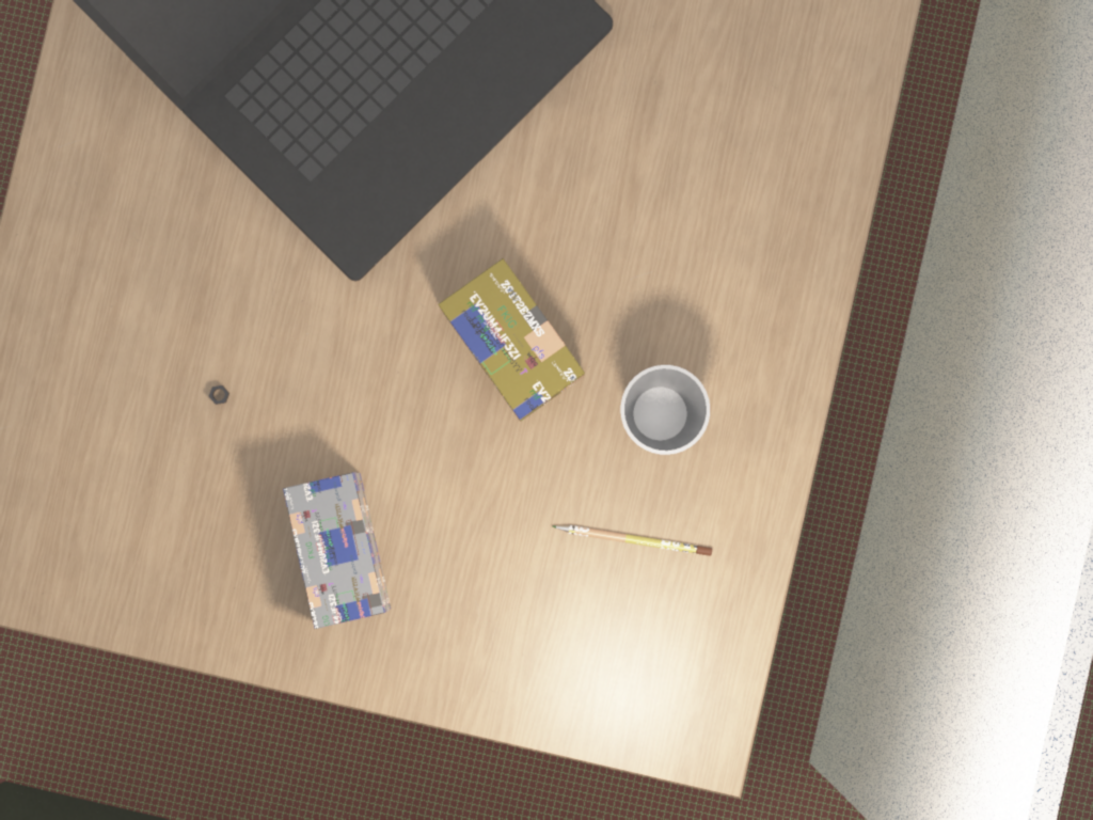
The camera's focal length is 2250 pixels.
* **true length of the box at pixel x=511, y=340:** 0.13 meters
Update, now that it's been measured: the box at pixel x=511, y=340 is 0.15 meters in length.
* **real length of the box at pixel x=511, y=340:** 0.15 meters
